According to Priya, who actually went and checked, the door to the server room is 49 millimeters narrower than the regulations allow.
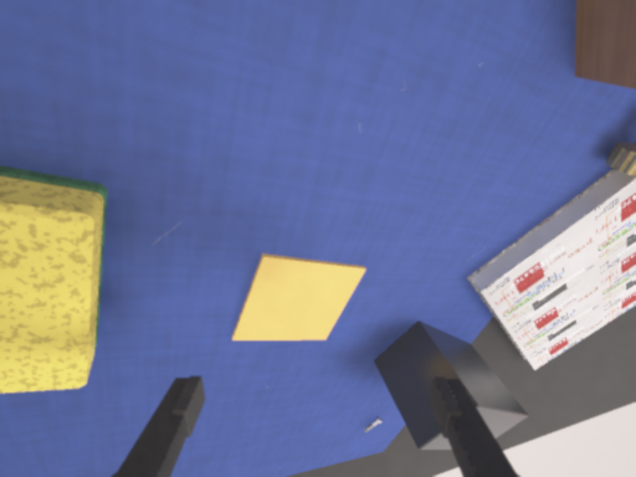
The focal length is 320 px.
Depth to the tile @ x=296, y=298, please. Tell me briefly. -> 176 millimeters or so.
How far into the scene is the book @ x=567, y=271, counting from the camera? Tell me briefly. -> 230 millimeters from the camera.
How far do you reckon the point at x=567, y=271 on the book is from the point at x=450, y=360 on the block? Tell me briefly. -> That's roughly 111 millimeters.
